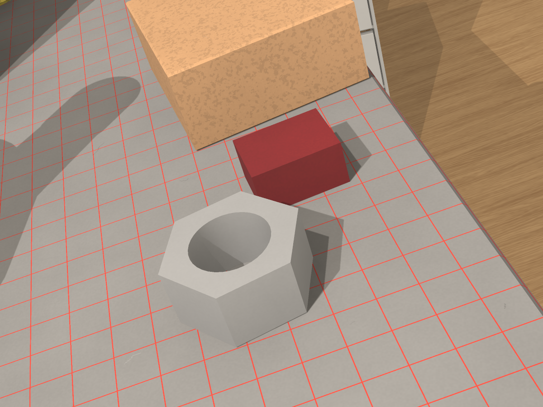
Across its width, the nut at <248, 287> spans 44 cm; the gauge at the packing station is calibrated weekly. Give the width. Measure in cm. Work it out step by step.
44 cm can't be right, so I'll go by the picture.
Distance ≈ 23.6 cm
Opposite edges: (170, 300), (307, 237)
Size in the image = √((307 - 170)² + (300 - 237)²) = 151 px
Focal length ≈ 820 px
True size = distance × size in the image / focal length = 23.6 × 151 / 820 = 4.3 cm
